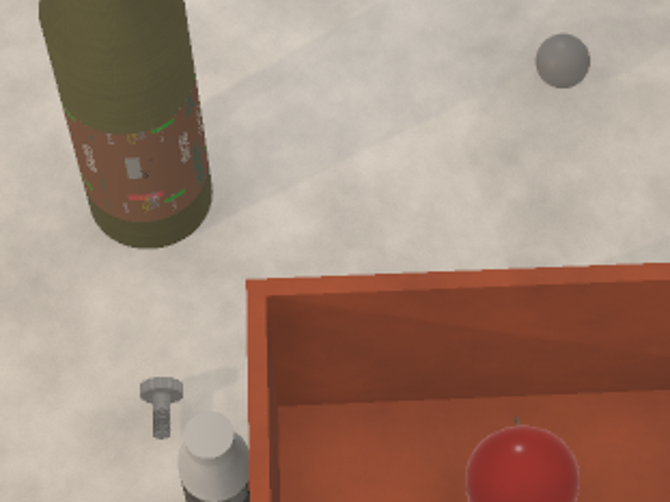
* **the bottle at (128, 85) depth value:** 1166 mm
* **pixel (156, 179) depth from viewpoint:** 1271 mm
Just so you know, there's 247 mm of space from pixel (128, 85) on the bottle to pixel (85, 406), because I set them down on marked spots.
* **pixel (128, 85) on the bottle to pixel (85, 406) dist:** 247 mm
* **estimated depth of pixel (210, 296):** 1335 mm
